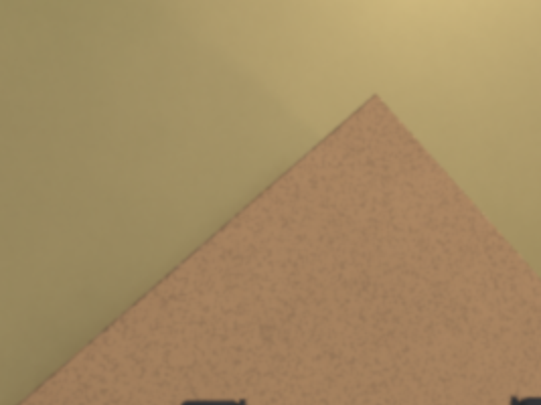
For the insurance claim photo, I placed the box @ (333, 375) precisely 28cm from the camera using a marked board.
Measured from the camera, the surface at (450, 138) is 38.2cm away.
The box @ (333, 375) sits 28cm from the camera.
